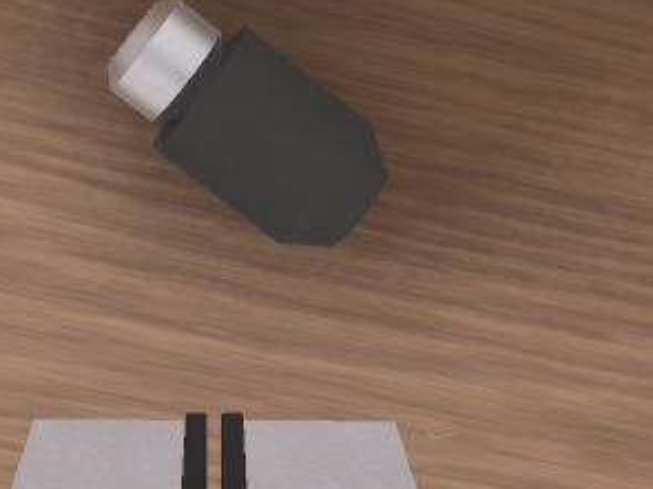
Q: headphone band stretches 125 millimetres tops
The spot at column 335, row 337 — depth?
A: ~246 millimetres
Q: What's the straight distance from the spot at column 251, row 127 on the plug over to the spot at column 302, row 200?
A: ~14 millimetres
